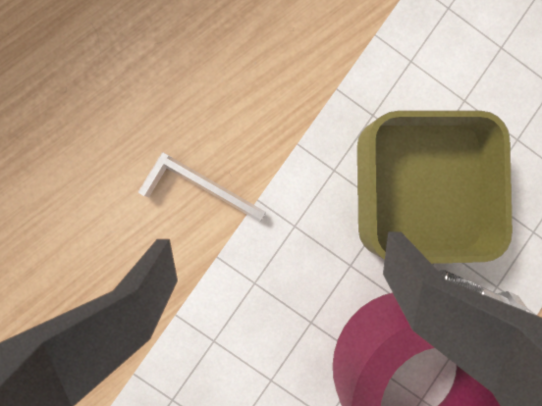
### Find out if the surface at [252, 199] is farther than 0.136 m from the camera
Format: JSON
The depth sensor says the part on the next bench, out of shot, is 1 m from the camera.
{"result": true}

